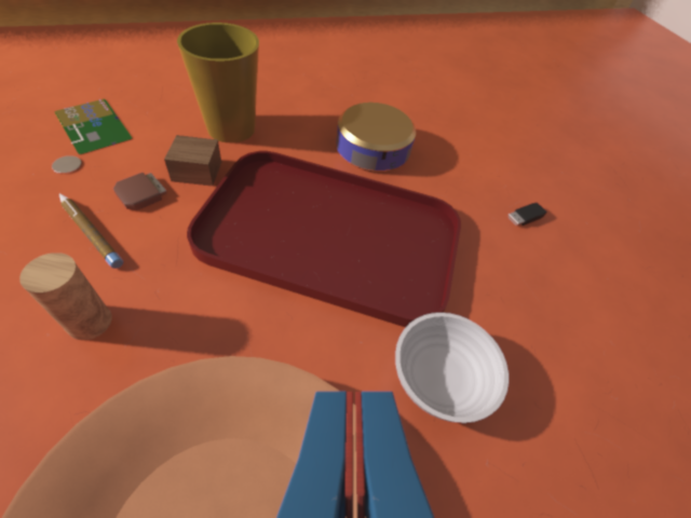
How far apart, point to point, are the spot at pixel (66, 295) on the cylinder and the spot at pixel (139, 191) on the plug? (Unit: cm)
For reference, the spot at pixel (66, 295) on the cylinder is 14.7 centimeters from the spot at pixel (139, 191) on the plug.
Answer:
Straight line: 14.7 centimetres.
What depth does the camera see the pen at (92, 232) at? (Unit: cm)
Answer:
Depth: 33.8 centimetres.
